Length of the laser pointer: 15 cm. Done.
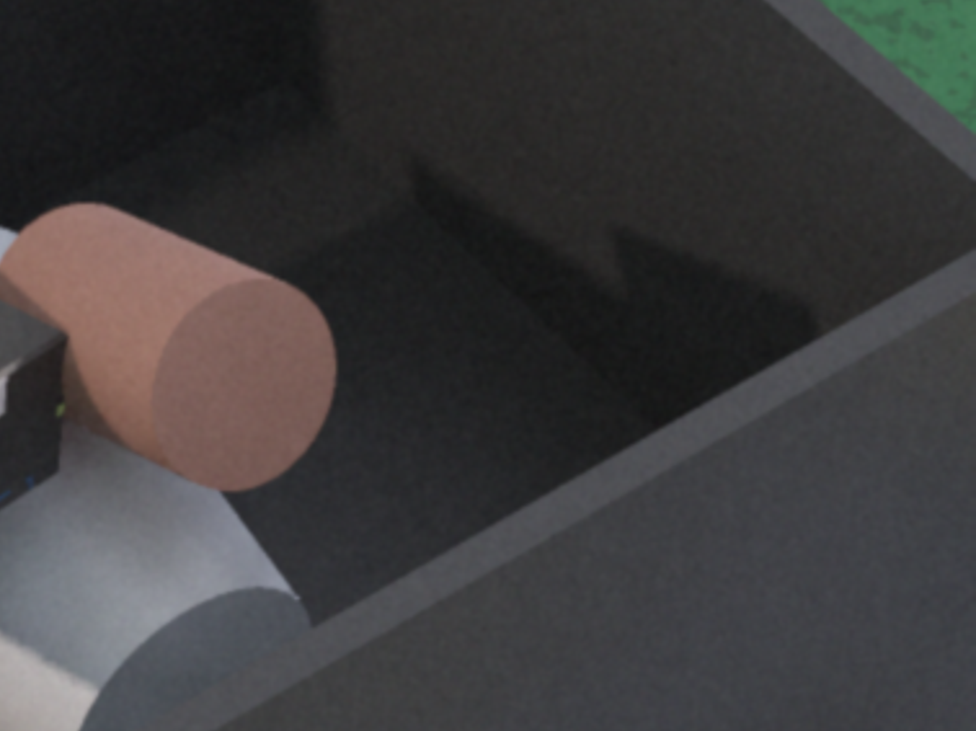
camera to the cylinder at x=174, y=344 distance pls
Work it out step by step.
True span ≈ 5.8 cm
Edges: (1, 264), (320, 423)
Span in pixels = √((320 - 1)² + (423 - 264)²) = 356 px
Focal length ≈ 6180 px
Depth = focal length · true span / span in pixels = 6180 · 5.8 / 356 = 100.7 cm
